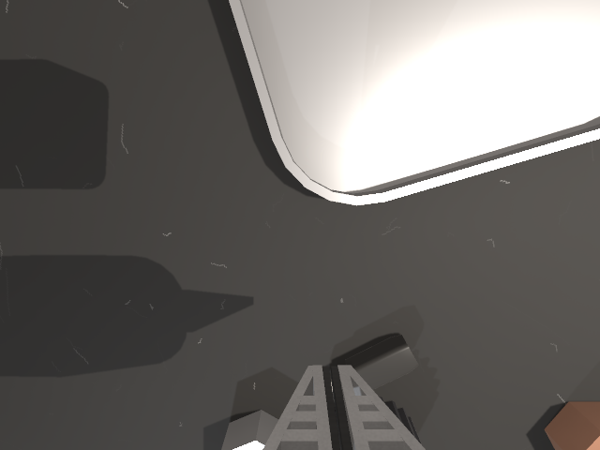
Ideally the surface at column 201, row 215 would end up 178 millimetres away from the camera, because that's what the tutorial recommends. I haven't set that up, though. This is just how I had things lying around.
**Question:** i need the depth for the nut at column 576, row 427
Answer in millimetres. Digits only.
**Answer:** 163

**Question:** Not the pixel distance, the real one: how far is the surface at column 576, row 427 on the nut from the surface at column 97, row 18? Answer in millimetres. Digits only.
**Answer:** 321

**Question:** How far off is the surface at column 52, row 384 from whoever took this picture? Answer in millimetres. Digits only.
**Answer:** 178

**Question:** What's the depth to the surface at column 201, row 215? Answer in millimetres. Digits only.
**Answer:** 154

